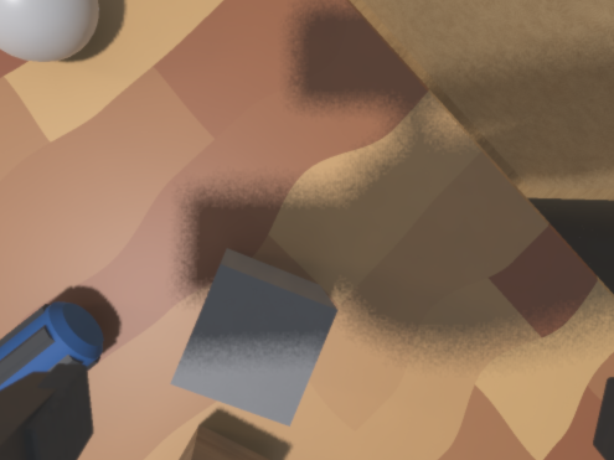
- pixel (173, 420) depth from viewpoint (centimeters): 19
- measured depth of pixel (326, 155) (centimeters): 18.8
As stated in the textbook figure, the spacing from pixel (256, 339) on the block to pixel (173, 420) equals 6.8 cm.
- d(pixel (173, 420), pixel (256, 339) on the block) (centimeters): 6.8
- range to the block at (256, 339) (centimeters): 14.9
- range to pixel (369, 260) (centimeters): 19.3
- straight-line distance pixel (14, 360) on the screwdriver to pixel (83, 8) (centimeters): 11.6
